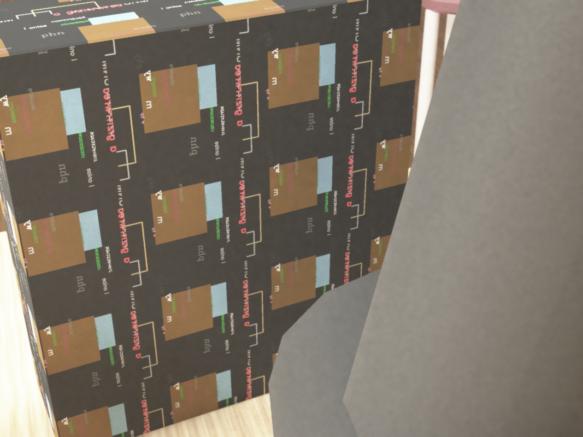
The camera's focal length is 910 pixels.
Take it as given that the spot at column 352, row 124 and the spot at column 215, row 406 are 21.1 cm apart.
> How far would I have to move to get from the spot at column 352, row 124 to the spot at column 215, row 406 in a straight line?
21.1 cm
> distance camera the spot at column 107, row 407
~56.2 cm
